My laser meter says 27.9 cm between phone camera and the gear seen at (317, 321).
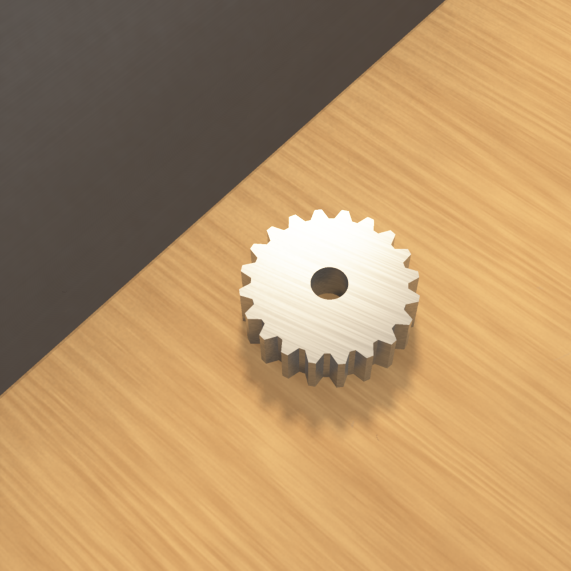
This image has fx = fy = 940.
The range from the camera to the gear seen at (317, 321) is 27.9 cm.
